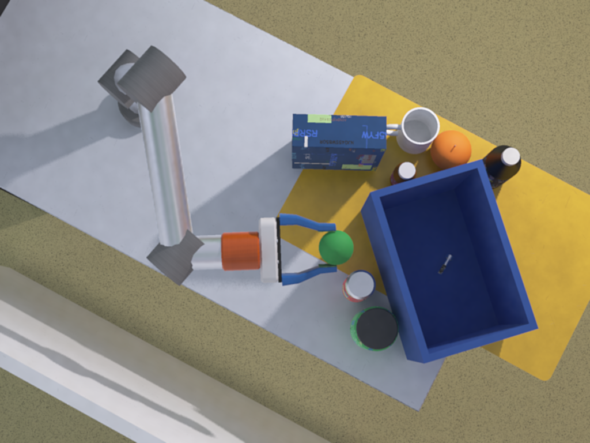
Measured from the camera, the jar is 152 cm away.
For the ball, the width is 5 cm.
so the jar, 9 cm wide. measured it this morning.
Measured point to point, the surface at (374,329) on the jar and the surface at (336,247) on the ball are 24 cm apart.
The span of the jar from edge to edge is 9 cm.
